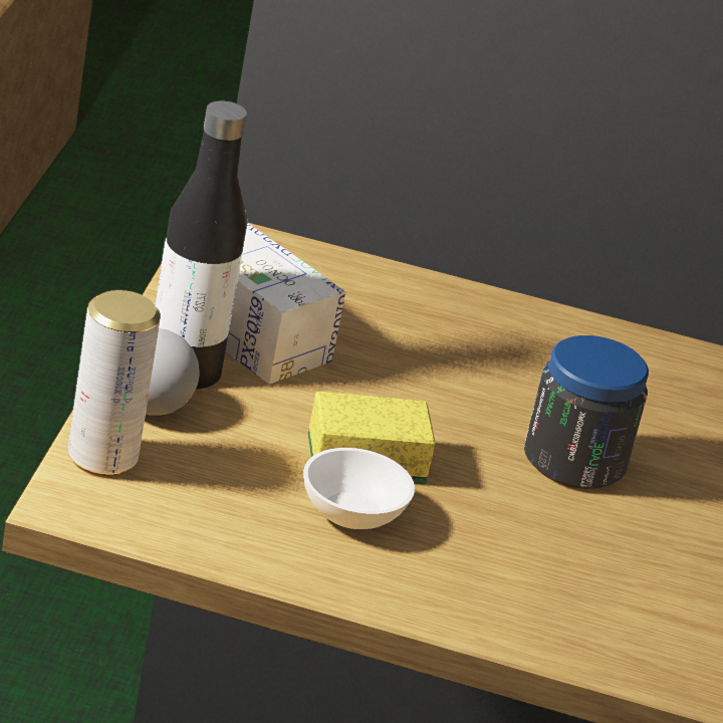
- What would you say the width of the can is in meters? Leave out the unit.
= 0.05
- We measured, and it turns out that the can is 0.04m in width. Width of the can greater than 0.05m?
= No
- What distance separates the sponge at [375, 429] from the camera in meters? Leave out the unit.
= 1.59
